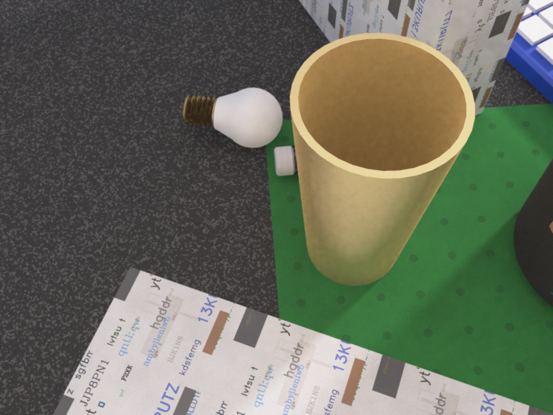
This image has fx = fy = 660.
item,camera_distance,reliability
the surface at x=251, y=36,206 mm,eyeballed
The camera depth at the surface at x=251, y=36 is 409 mm.
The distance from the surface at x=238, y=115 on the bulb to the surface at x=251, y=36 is 89 mm.
